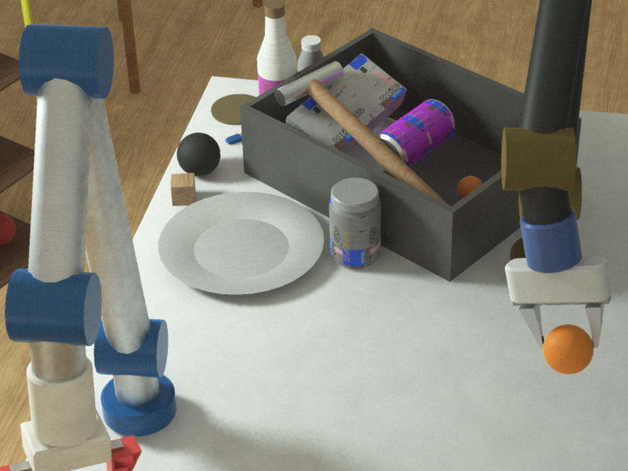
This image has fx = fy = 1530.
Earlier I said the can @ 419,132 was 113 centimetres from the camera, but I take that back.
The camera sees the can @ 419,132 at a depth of 221 centimetres.
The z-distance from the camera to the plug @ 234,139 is 240 centimetres.
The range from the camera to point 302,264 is 214 centimetres.
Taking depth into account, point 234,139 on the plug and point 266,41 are 18 centimetres apart.
